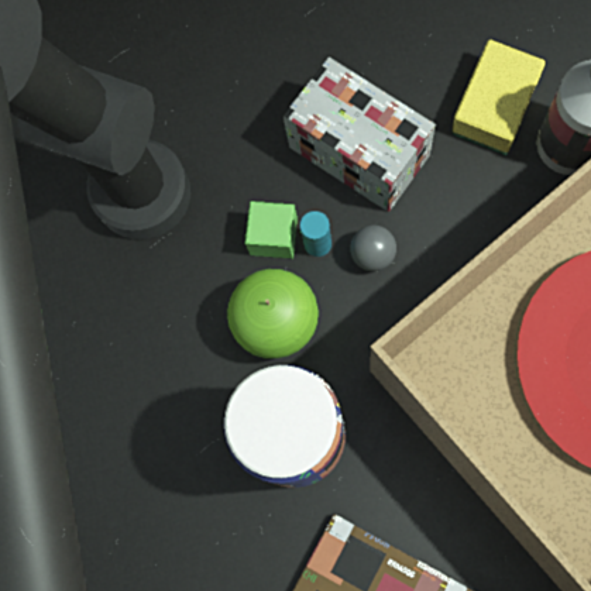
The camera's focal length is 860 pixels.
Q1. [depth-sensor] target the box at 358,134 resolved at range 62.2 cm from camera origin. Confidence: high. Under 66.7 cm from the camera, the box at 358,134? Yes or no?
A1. Yes.

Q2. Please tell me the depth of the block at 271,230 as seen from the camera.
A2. 62.9 cm.

